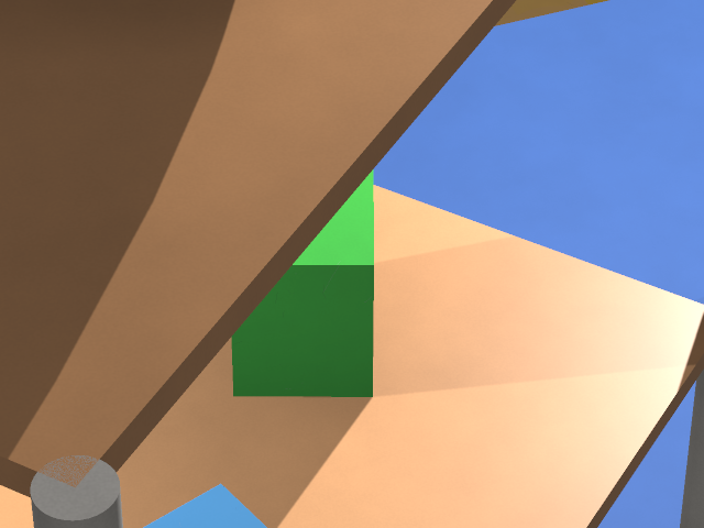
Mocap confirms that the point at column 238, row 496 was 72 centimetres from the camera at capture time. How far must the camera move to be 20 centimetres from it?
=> That comes to 52 centimetres.
